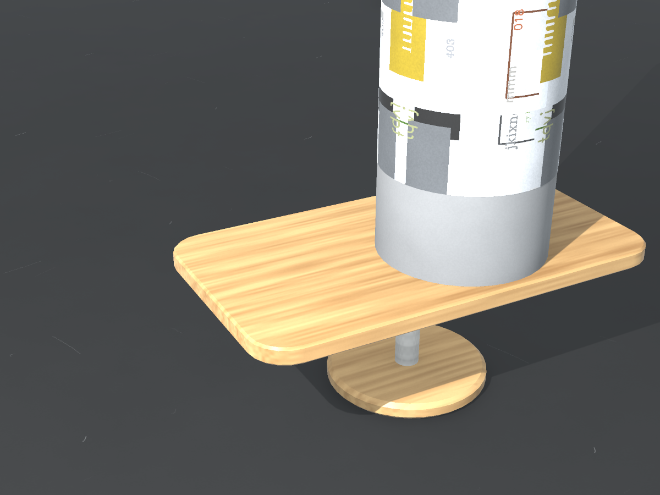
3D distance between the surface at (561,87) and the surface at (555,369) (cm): 15.1
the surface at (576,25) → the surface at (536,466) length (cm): 74.5
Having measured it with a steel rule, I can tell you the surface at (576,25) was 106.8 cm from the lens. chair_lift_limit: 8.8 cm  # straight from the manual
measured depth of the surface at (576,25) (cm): 106.8
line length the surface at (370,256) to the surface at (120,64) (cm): 56.2
